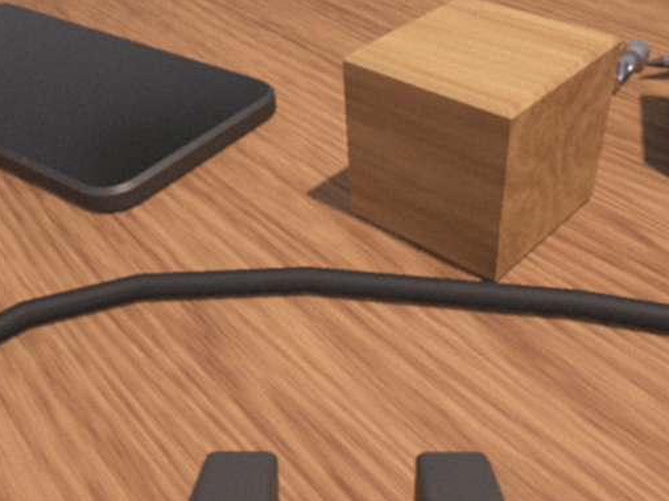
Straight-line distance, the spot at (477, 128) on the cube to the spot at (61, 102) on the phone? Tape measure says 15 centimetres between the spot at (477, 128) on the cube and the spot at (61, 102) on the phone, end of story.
It comes to 15 centimetres.
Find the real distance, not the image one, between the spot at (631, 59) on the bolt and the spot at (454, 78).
It comes to 12 centimetres.
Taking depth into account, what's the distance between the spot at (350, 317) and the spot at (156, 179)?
8 centimetres
